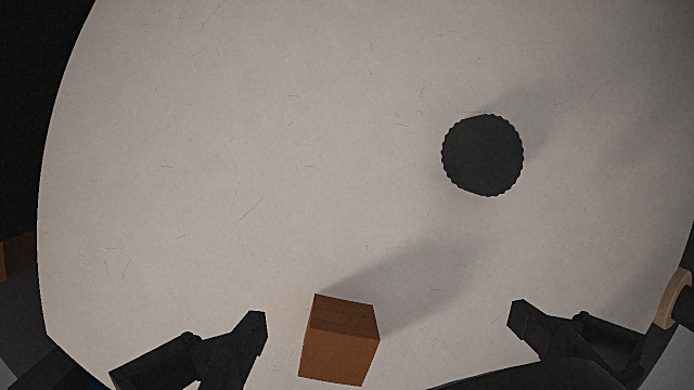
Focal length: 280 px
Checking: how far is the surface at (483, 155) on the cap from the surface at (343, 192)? Estimated: 79 millimeters.
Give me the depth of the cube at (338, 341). Looks like 132 millimeters.
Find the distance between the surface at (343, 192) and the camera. It's 157 millimeters away.
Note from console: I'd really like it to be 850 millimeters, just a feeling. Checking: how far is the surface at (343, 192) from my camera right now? Its depth is about 157 millimeters.
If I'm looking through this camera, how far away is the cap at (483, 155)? The cap at (483, 155) sits about 136 millimeters away.
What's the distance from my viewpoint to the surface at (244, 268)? 163 millimeters or so.
